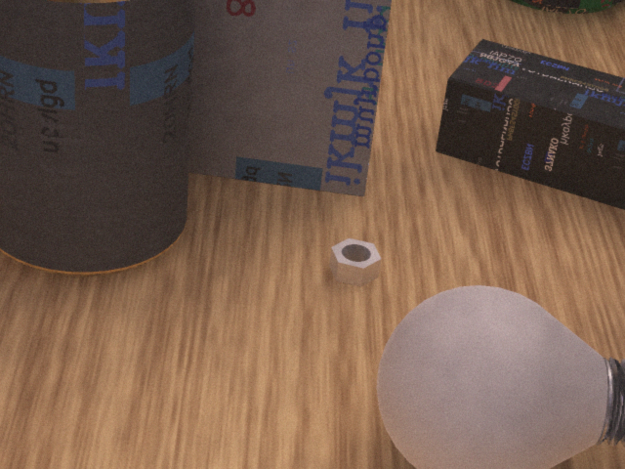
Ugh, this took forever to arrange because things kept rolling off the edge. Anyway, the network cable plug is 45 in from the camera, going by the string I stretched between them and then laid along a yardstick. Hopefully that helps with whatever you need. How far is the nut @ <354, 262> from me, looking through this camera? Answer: 17.3 in.
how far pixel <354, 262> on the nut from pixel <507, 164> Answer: 4.1 in.
